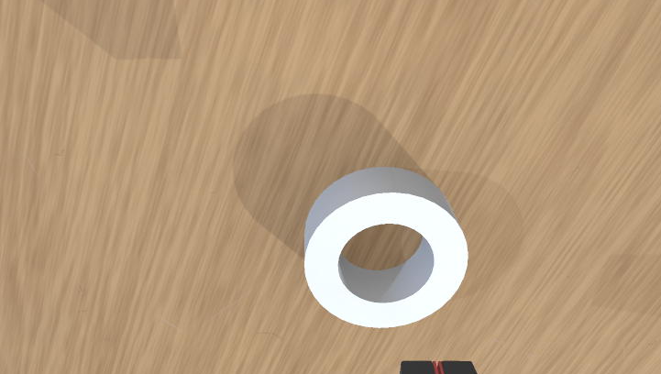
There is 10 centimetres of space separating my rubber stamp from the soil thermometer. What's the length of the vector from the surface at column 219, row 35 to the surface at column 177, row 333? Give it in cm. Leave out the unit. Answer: 12
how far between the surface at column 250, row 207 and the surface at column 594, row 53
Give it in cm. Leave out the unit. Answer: 12.2
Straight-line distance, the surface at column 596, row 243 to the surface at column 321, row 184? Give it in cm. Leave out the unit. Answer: 10.5
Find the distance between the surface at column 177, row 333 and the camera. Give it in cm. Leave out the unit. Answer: 21.5
